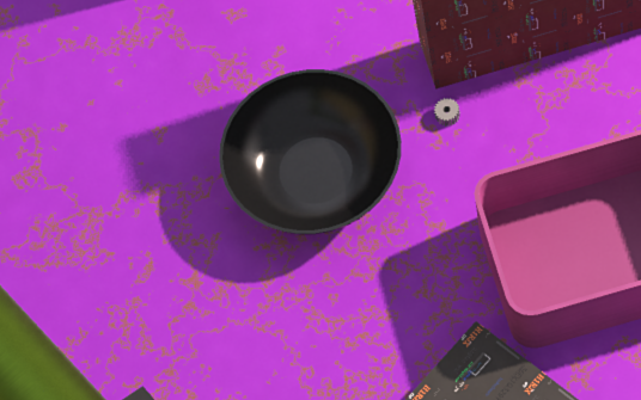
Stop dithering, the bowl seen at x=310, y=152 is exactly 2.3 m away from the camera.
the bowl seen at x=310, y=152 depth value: 2.3 m
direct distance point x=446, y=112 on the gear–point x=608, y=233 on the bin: 0.2 m
